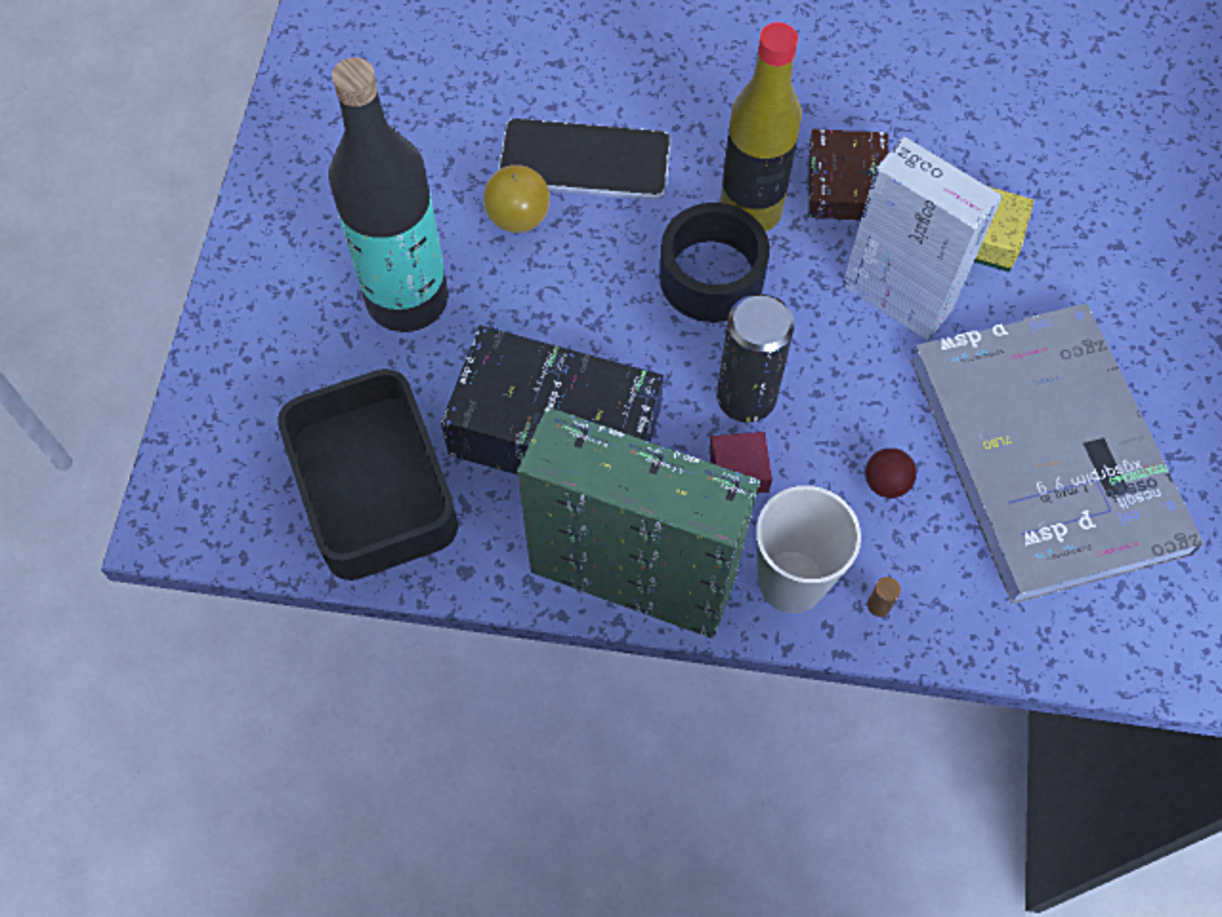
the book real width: 17cm.
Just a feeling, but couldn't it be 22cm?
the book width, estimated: 17cm.
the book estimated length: 24cm.
